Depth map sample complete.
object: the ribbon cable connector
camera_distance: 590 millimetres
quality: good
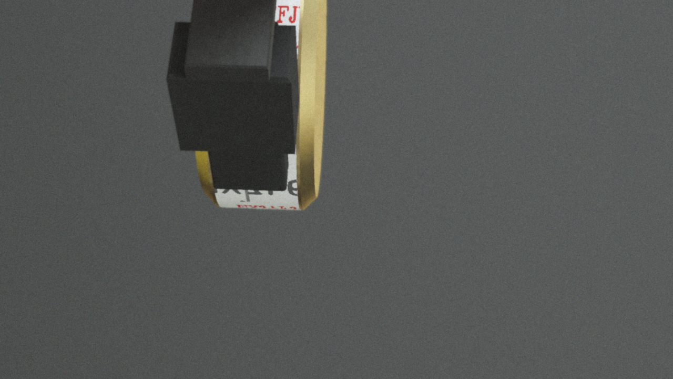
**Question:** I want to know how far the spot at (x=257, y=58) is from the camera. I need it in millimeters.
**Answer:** The camera is 271 millimetres from the spot at (x=257, y=58).

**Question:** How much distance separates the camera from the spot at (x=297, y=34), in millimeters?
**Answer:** Looks like 333 millimetres.

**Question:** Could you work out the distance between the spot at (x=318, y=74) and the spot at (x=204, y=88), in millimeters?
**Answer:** About 83 millimetres.

